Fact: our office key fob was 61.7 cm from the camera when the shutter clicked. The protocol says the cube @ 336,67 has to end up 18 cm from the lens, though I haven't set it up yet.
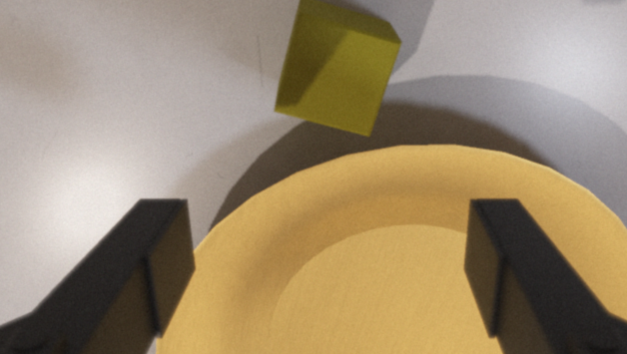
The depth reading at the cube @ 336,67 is 15.2 cm.
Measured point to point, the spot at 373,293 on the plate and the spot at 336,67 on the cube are 10.2 cm apart.
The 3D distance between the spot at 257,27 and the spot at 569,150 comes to 11.7 cm.
